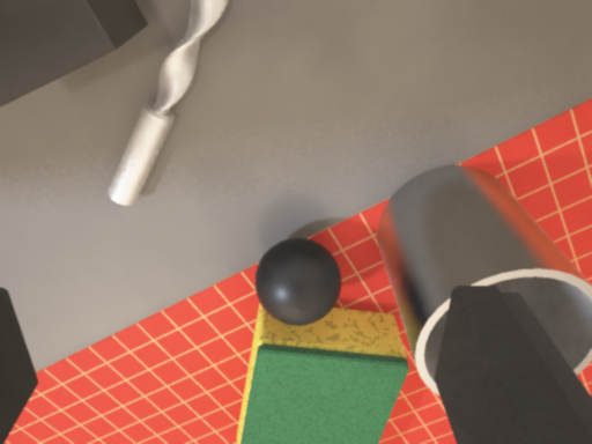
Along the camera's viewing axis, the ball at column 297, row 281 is 0.204 m out.
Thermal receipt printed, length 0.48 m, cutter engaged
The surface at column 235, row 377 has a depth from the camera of 0.284 m.
